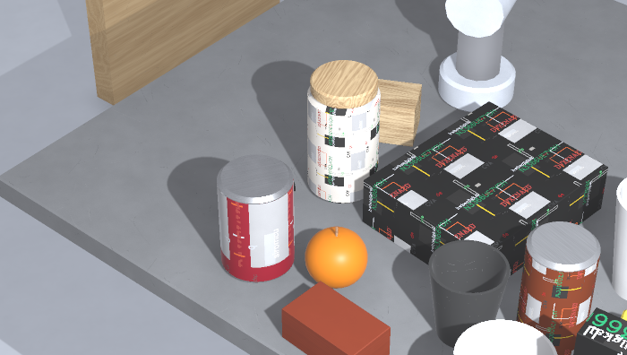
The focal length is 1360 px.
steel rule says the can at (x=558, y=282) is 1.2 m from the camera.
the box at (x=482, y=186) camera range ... 1.37 m
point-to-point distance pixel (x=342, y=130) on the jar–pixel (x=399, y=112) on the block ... 0.14 m
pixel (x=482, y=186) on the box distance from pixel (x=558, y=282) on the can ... 0.2 m
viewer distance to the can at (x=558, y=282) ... 1.2 m
